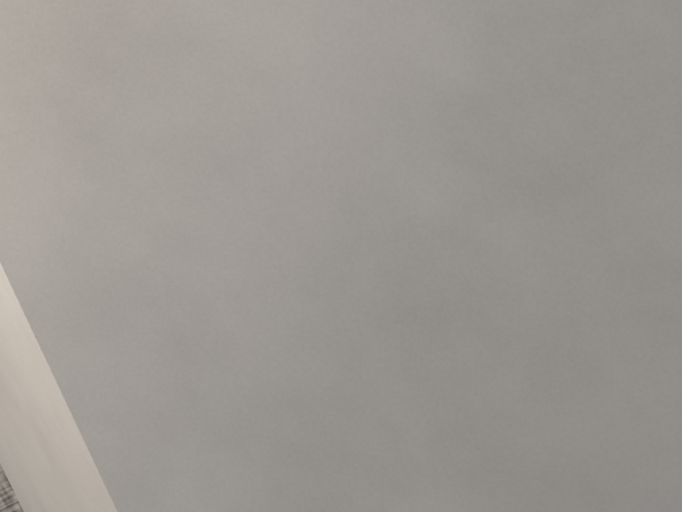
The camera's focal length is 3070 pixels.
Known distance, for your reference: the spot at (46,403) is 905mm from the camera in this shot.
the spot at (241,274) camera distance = 802mm
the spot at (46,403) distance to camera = 905mm
